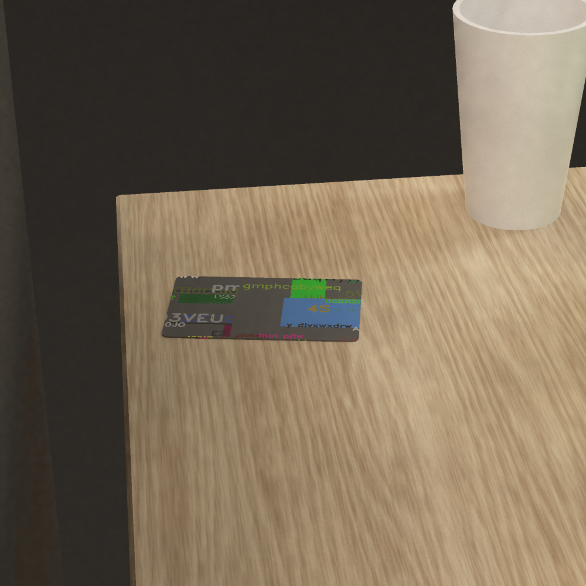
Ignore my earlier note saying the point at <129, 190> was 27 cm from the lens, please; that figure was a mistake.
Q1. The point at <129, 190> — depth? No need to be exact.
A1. The camera is 252 cm from the point at <129, 190>.

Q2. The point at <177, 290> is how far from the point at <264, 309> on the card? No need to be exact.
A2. Estimated: 4 cm.

